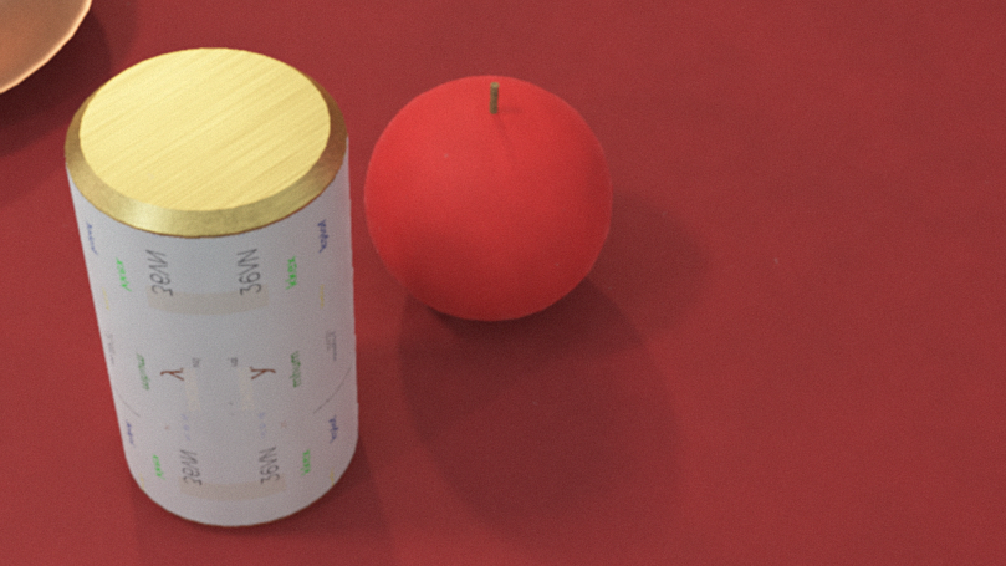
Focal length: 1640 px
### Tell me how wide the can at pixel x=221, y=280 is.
6.4 cm

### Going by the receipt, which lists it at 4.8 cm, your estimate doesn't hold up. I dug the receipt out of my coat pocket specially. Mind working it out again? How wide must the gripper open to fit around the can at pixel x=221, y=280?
4.8 cm

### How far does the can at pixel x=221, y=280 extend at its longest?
9.9 cm

